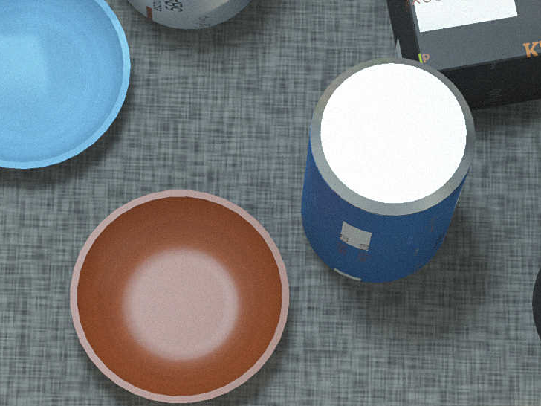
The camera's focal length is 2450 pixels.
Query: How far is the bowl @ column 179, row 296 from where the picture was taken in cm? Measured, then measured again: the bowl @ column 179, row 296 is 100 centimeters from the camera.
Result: 100 centimeters
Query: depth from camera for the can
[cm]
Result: 89.9 centimeters
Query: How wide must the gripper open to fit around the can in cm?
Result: 5.8 centimeters
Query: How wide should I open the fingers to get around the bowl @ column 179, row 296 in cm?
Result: 8.8 centimeters
